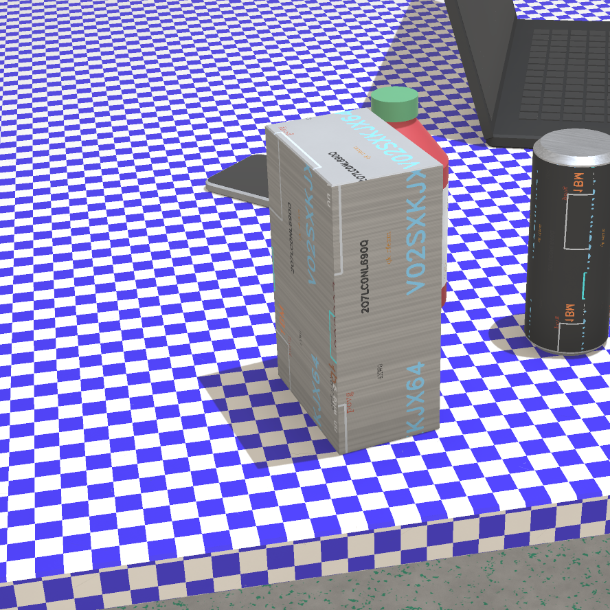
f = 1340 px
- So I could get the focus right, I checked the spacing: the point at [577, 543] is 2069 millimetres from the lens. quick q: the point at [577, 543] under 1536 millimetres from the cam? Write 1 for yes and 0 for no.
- 0
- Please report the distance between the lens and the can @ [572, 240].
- 797 millimetres.
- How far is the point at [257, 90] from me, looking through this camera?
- 1299 millimetres.
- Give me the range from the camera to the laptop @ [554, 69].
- 1284 millimetres.
